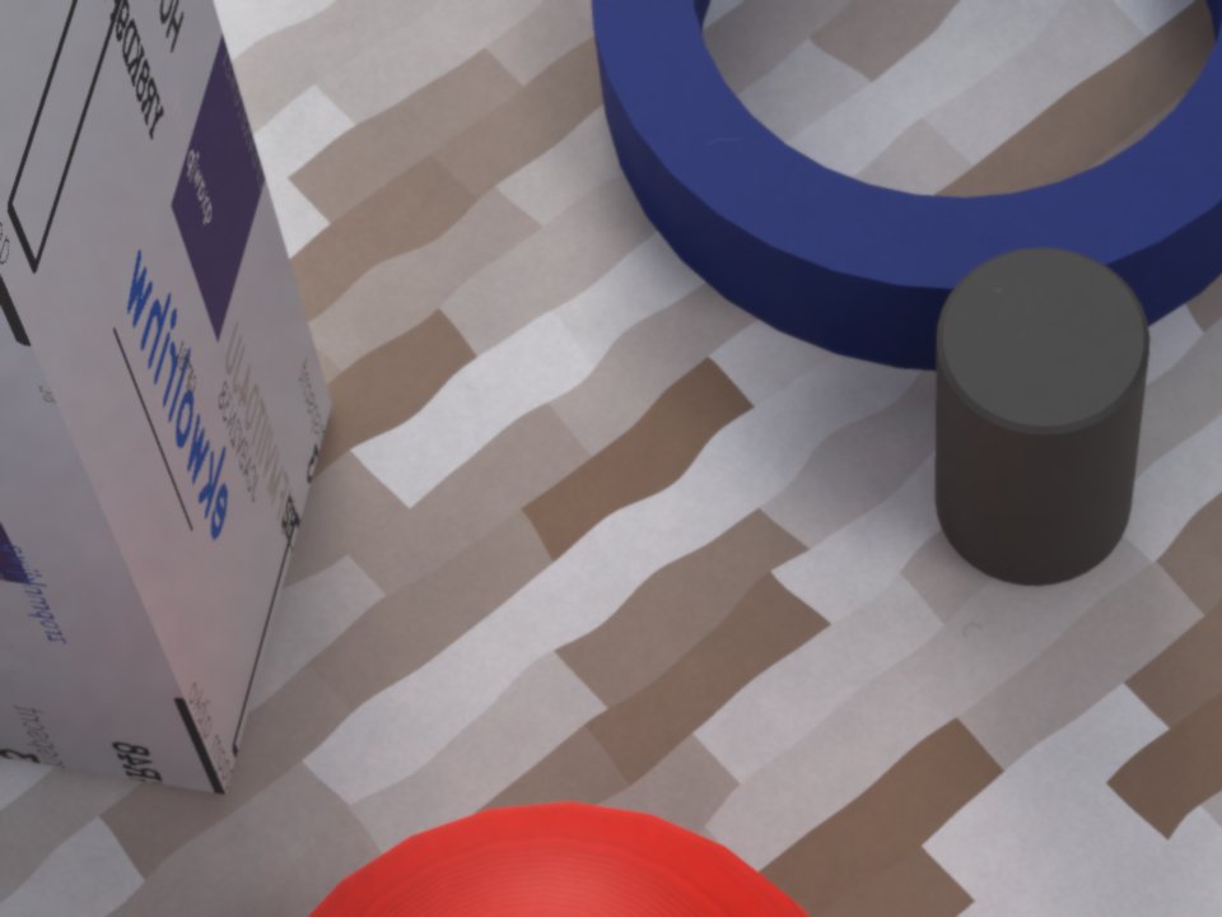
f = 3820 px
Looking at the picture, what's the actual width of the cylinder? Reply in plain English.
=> The span of the cylinder from edge to edge is 0.026 m.
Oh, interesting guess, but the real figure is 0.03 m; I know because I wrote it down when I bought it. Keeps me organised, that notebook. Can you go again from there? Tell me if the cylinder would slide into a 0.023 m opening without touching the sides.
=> no
